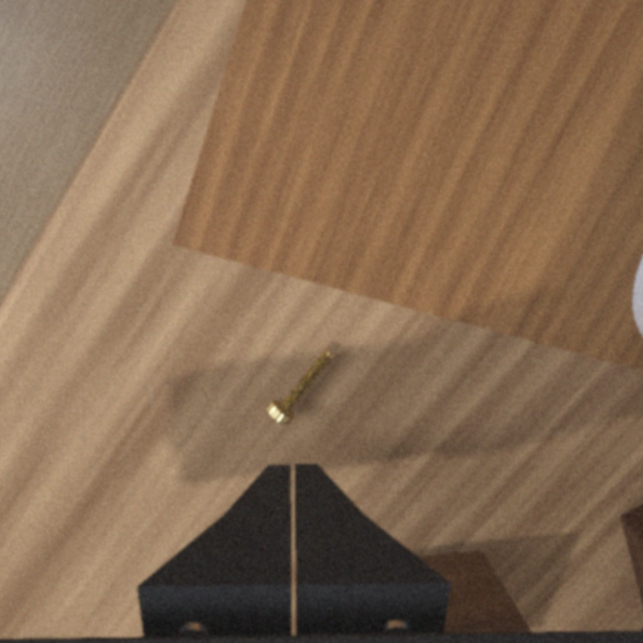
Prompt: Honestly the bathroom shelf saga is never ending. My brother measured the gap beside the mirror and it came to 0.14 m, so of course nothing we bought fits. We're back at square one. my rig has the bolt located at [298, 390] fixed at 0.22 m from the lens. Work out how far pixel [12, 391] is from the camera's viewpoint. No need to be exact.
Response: 0.2 m

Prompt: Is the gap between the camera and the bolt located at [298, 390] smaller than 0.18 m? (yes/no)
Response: no

